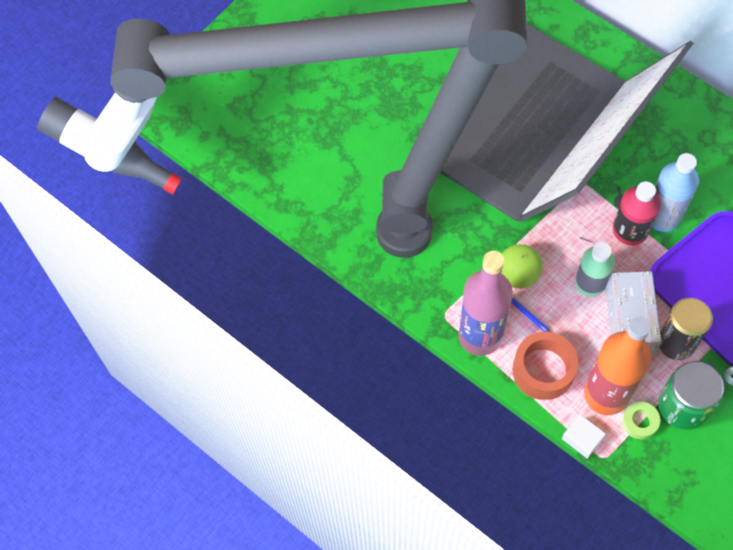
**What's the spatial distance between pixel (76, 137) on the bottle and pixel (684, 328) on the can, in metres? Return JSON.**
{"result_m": 1}

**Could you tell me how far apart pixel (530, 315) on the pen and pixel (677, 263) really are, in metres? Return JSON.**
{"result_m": 0.28}

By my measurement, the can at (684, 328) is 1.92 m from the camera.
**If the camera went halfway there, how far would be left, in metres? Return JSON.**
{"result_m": 0.96}

